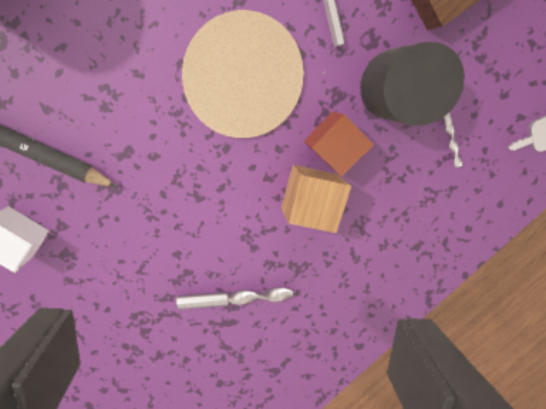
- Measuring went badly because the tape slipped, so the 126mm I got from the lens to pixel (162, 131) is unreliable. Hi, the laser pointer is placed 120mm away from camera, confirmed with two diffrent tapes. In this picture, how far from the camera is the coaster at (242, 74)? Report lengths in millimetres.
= 275
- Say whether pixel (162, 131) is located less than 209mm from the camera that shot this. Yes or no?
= no
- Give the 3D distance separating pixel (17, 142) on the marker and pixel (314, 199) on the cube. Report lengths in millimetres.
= 222
